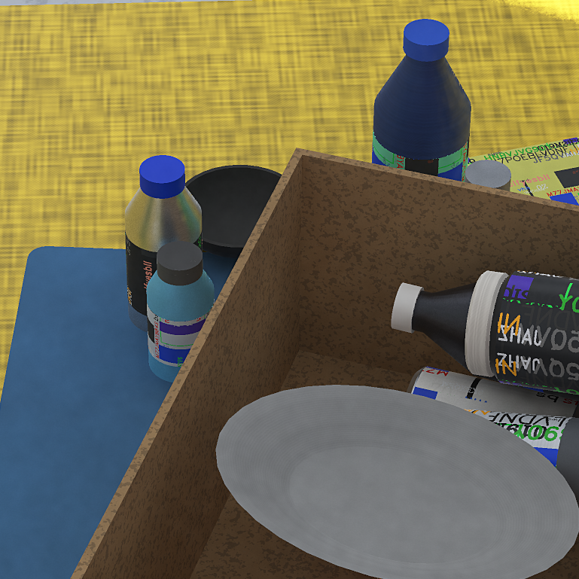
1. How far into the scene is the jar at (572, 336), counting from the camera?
Approx. 1.61 meters.
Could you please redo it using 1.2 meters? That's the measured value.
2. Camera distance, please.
1.2 meters.
